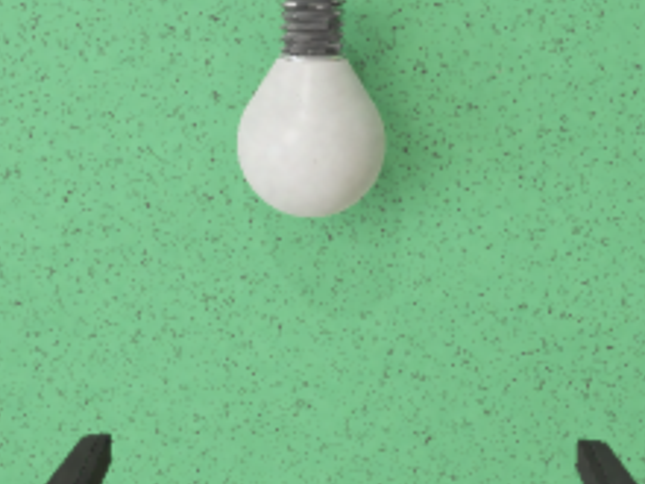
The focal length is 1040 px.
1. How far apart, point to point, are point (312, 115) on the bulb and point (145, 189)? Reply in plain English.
It comes to 6.7 centimeters.
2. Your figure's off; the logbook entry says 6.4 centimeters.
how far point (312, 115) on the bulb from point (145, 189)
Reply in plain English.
6.4 centimeters, going by the figure you gave.
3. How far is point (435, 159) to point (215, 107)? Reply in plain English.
6 centimeters
